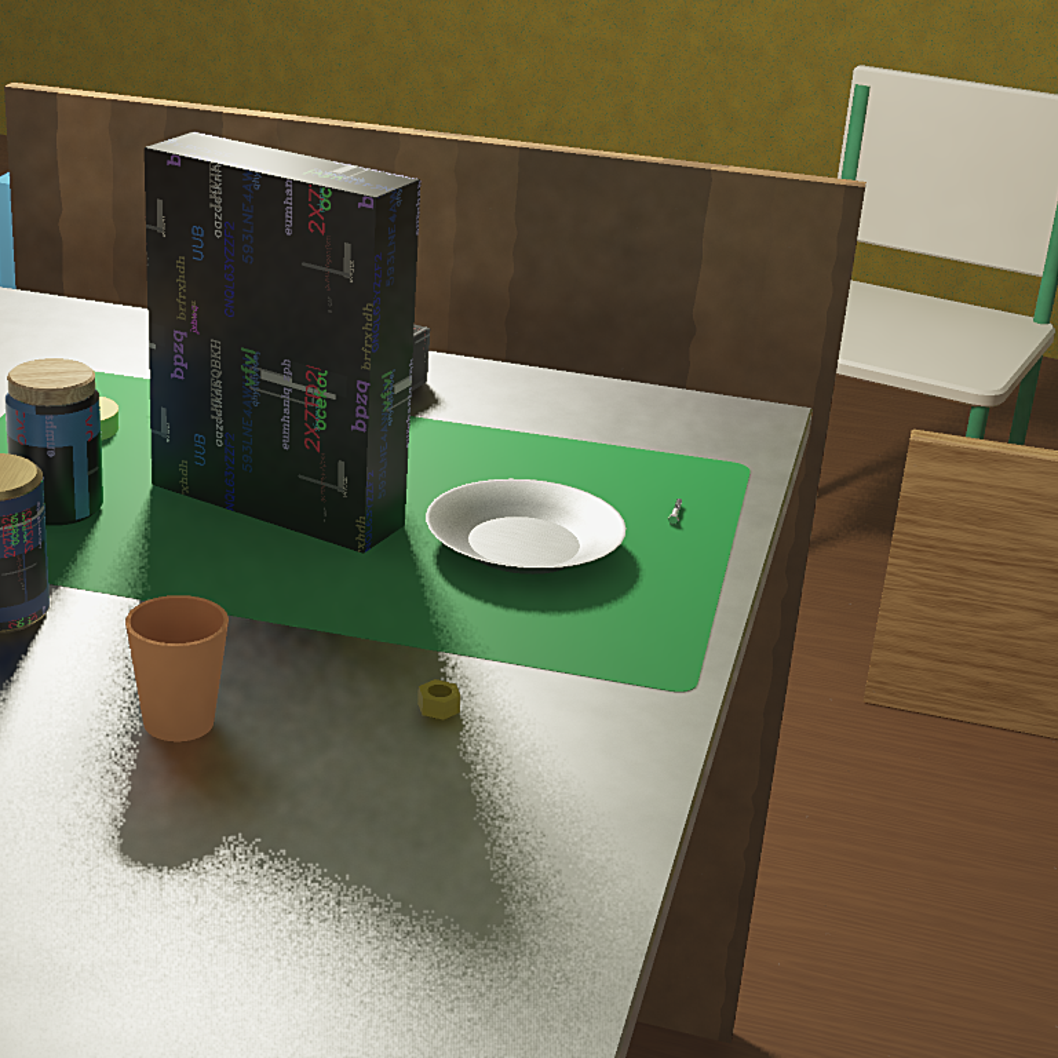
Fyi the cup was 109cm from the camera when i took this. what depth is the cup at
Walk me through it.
Distance = 109.0 cm (as stated)
No estimate is needed, so the answer is 109.0 cm.
